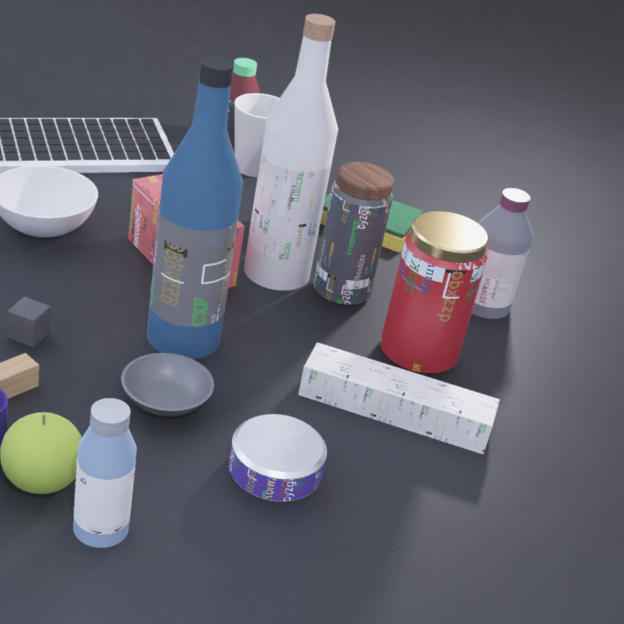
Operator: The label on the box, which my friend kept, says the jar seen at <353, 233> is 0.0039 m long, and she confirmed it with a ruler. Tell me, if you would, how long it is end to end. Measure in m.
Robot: I think there's been a mix-up: it looks like 0.159 m, not 0.0039 m.
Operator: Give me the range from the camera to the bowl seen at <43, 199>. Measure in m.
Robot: About 1.353 m.
